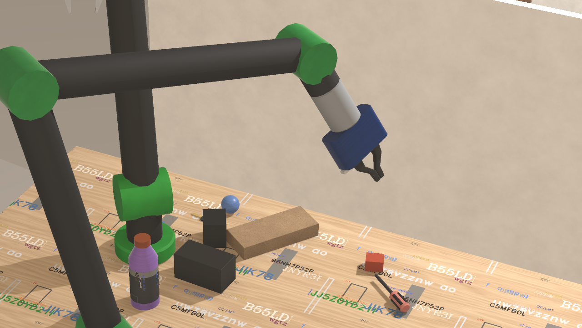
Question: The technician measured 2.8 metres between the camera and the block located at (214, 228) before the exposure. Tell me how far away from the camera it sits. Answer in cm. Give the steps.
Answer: Distance = 280.0 cm (from the question)
So the depth is 280.0 cm.
